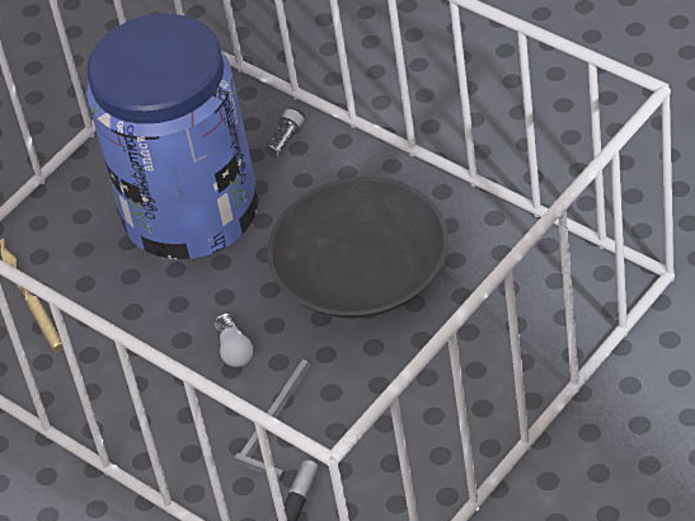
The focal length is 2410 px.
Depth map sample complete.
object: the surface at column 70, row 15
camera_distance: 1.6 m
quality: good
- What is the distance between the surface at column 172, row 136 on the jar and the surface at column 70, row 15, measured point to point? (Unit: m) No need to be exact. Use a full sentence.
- Going straight from the surface at column 172, row 136 on the jar to the surface at column 70, row 15 covers 0.3 m.
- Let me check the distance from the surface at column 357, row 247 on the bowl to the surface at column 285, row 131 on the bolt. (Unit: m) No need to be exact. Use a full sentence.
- From the surface at column 357, row 247 on the bowl to the surface at column 285, row 131 on the bolt it is 0.1 m.
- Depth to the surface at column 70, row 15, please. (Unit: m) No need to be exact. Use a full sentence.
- Measured from the camera, the surface at column 70, row 15 is 1.6 m away.
